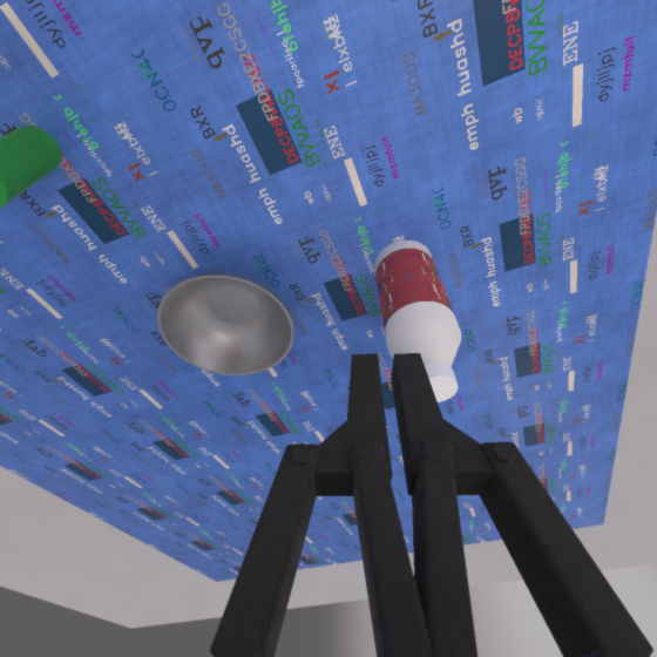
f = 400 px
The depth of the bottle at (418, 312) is 310 mm.
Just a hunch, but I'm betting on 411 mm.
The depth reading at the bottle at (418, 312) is 310 mm.
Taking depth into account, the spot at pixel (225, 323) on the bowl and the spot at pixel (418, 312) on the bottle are 239 mm apart.
